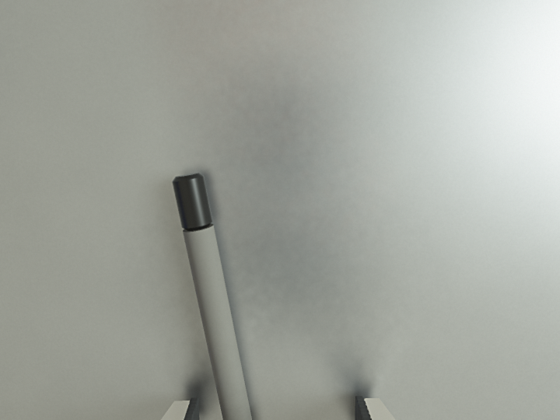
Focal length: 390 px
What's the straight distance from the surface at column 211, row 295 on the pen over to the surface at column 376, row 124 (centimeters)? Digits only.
6.1

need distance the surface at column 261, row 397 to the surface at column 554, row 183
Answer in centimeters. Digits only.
9.9

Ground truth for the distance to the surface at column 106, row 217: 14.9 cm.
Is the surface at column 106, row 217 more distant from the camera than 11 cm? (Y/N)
Y

